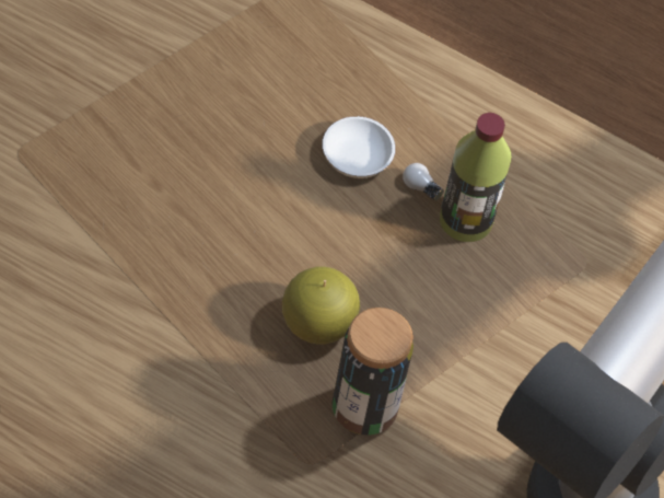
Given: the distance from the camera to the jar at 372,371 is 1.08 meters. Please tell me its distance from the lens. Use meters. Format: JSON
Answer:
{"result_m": 1.08}
